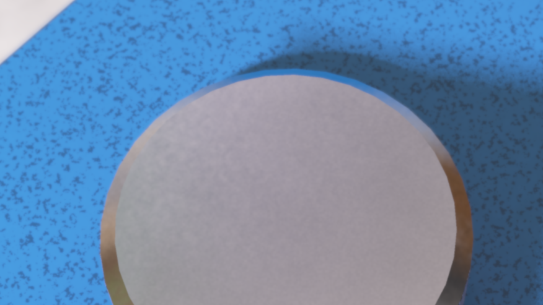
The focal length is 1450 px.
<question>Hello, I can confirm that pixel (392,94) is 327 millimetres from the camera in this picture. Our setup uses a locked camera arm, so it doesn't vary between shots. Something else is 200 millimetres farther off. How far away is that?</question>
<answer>527 millimetres</answer>
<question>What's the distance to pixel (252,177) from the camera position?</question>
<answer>Approximately 286 millimetres</answer>
